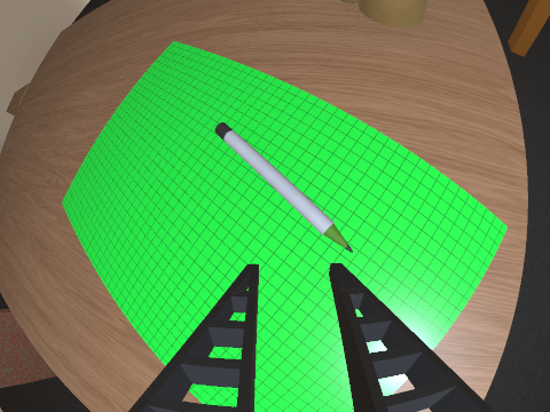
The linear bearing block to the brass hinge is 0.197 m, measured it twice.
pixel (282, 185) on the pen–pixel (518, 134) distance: 0.187 m
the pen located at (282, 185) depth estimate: 0.157 m
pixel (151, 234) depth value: 0.189 m
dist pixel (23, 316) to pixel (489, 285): 0.556 m
